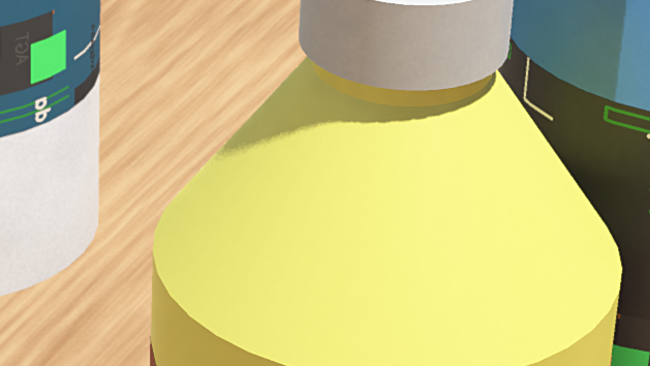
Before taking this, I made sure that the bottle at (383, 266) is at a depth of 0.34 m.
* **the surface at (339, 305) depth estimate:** 0.34 m
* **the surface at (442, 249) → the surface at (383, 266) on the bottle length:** 0.008 m
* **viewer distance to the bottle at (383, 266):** 0.34 m
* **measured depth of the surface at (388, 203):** 0.341 m
